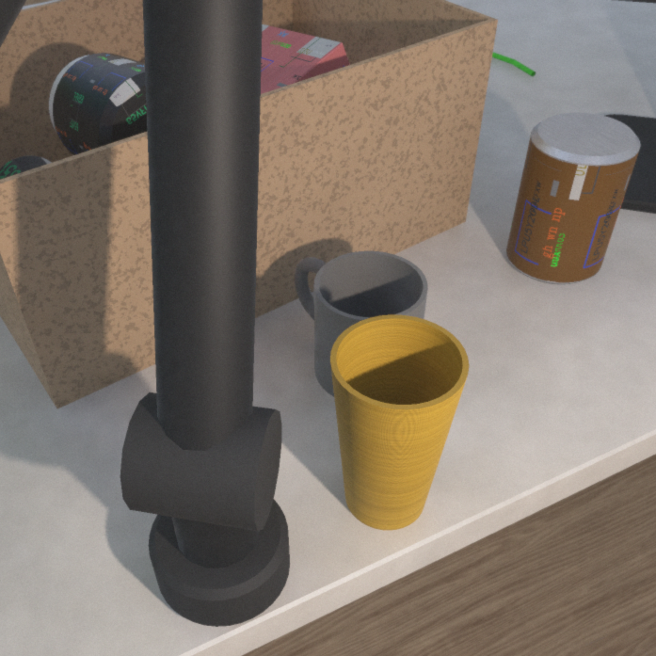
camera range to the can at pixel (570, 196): 52.1 cm
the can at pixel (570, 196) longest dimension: 12.5 cm
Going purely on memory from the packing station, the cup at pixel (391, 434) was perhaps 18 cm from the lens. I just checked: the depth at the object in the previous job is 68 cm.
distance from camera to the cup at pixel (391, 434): 35.4 cm
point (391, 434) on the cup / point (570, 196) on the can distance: 27.3 cm
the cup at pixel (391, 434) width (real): 5.9 cm
